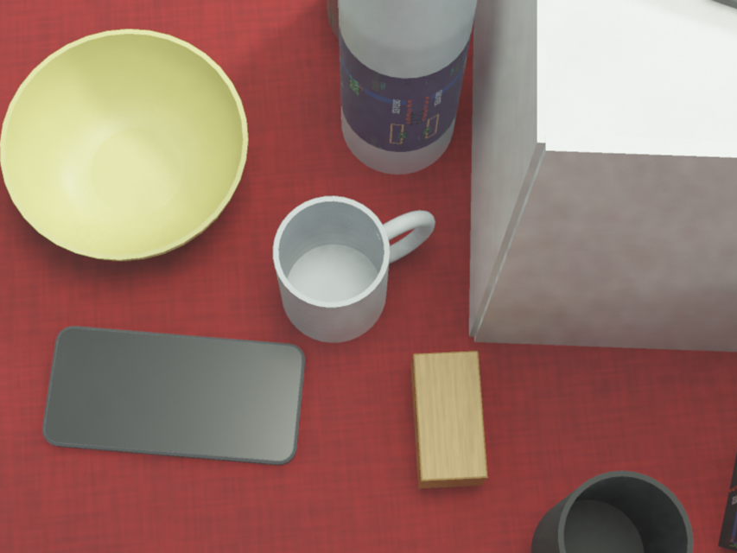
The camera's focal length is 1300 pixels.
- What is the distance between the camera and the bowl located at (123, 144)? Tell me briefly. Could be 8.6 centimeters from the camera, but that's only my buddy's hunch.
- The distance between the lens and the bowl located at (123, 144) is 86.7 centimeters.
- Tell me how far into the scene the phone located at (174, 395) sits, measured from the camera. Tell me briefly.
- The phone located at (174, 395) sits 81.5 centimeters from the camera.
